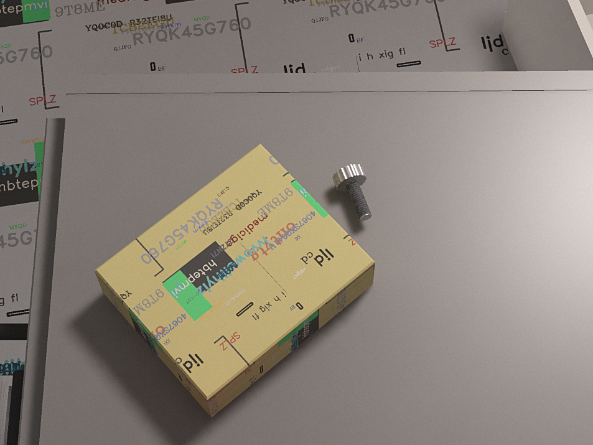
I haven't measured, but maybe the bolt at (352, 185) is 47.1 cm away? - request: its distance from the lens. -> The bolt at (352, 185) sits about 60 cm away.
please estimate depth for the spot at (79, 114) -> I'd say 62.7 cm.
